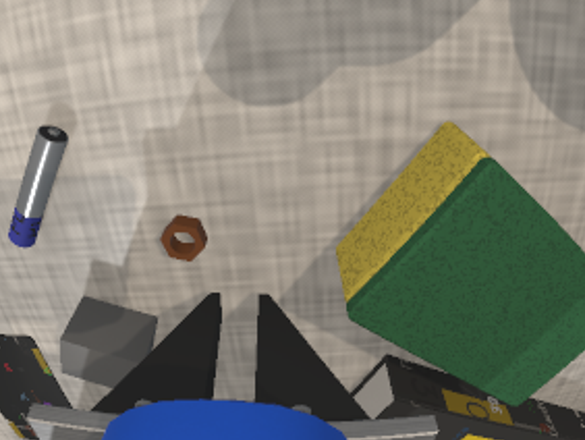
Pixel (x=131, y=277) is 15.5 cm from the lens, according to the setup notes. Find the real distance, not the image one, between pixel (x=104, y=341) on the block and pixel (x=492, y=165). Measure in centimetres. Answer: 13.3
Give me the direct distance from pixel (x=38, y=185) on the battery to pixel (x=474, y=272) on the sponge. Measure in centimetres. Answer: 13.1
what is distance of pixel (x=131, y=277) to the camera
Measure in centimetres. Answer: 15.5
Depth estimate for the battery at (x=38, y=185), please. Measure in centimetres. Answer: 12.5
